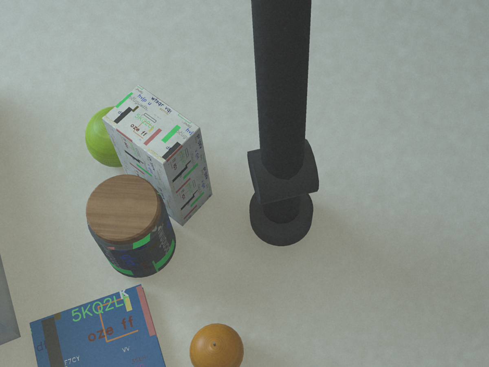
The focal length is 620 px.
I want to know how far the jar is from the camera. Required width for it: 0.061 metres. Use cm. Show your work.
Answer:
Actual size ≈ 8.3 cm
Opposite edges: (97, 243), (166, 208)
Size in the image = √((166 − 97)² + (243 − 208)²) = 77 px
Distance from the camera = focal length × actual size / size in the image = 620 × 8.3 / 77 = 66.8 cm
